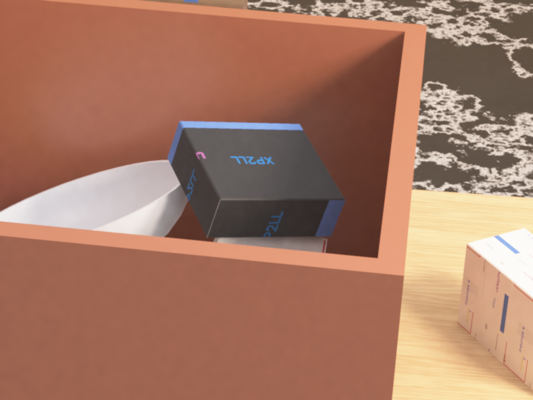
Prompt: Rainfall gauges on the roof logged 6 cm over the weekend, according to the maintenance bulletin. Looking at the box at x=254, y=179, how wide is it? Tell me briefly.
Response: I'd estimate 9 cm.

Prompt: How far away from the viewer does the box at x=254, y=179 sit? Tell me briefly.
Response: Around 94 cm.

